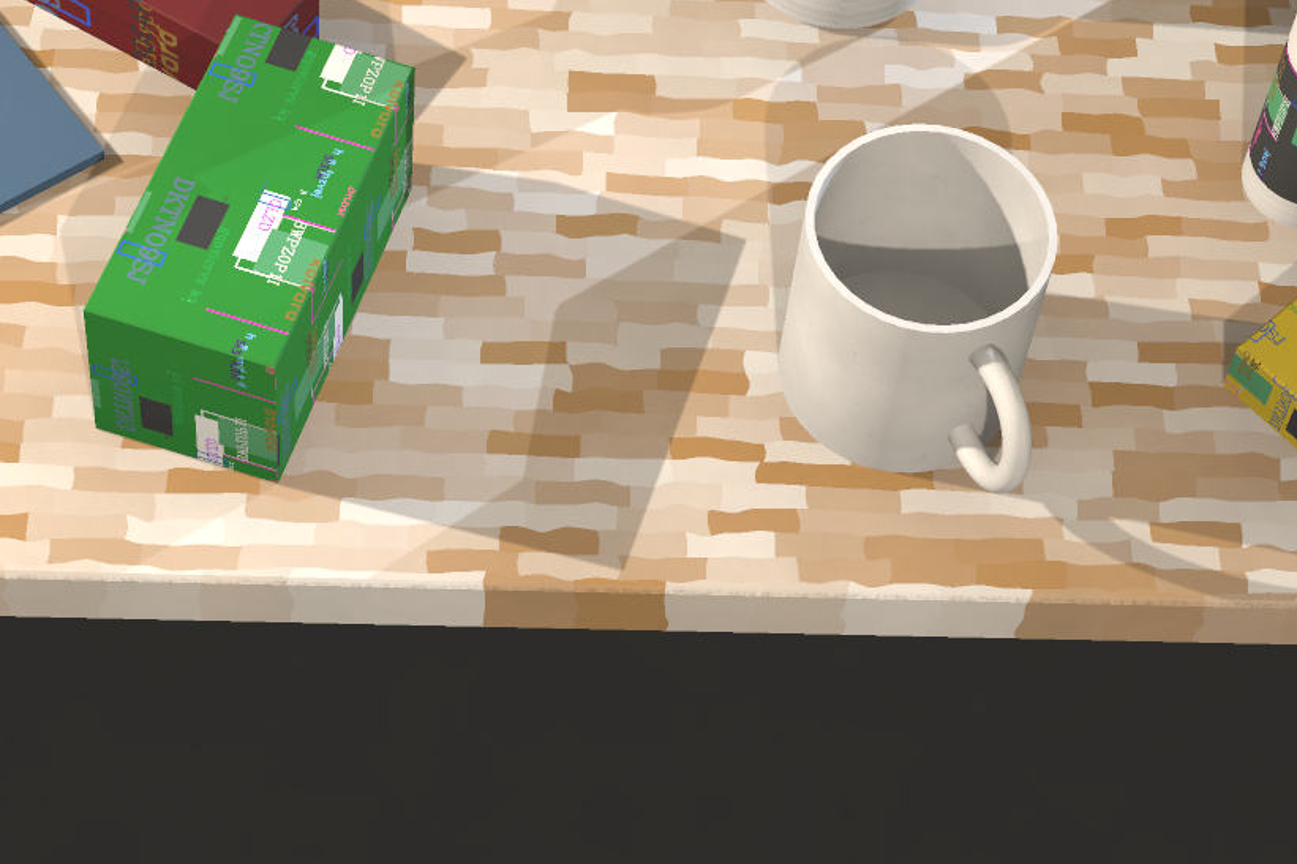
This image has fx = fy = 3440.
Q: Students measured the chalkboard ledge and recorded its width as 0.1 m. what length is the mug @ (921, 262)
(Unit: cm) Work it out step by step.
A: Depth ≈ 119.8 cm
Endpoints: (892, 470), (956, 129)
Size in pixels = √((956 - 892)² + (470 - 129)²) = 347 px
Real size = depth × size in pixels / focal length = 119.8 × 347 / 3440 = 12.1 cm
